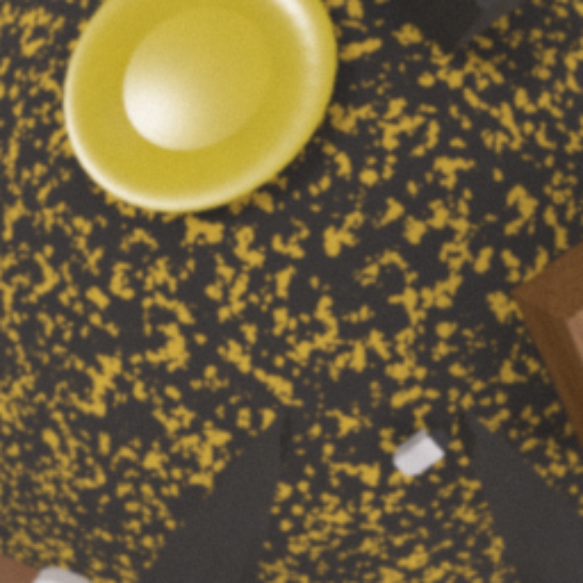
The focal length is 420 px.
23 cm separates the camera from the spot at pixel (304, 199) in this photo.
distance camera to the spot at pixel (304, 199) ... 23 cm
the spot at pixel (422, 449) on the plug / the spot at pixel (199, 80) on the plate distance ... 25.8 cm
